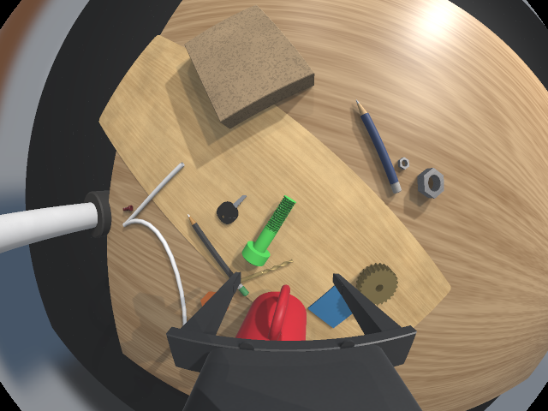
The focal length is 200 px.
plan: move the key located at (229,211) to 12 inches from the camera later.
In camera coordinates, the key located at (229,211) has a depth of 10 inches.
